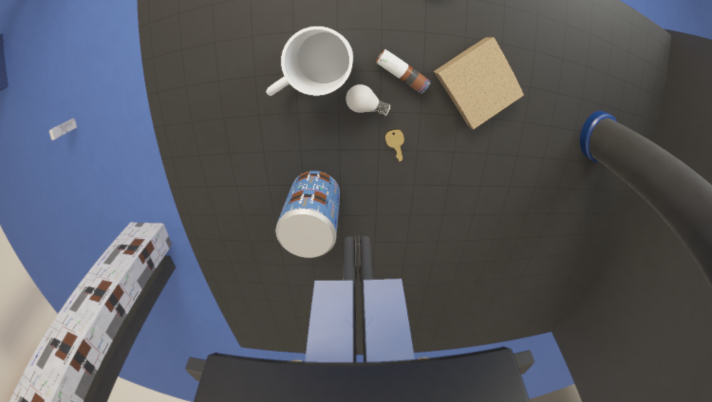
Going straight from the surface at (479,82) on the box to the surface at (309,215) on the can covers 0.268 meters.
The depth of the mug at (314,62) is 0.329 meters.
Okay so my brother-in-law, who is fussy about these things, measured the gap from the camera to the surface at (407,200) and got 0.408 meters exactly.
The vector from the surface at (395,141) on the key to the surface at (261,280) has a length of 0.344 meters.
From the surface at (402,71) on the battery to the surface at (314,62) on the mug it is 0.103 meters.
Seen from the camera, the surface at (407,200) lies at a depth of 0.408 meters.
